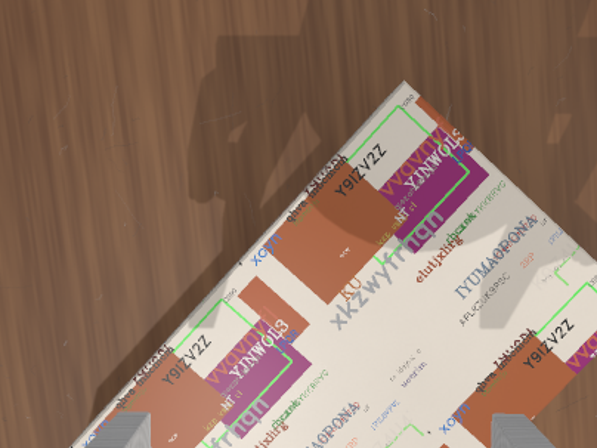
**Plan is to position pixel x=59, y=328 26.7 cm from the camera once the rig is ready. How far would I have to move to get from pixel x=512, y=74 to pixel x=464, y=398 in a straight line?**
Estimated: 10.6 cm.

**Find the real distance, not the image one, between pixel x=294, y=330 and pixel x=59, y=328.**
approx 9 cm

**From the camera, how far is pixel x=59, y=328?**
I'd estimate 20.8 cm.

